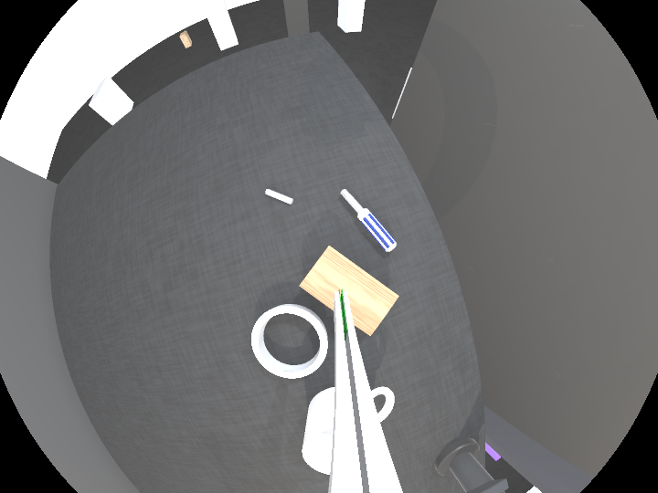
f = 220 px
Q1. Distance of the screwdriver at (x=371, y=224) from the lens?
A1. 269 mm.

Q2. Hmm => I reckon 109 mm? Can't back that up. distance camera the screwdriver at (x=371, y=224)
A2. 269 mm.

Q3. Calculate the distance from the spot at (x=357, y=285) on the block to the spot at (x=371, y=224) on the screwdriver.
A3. 82 mm.

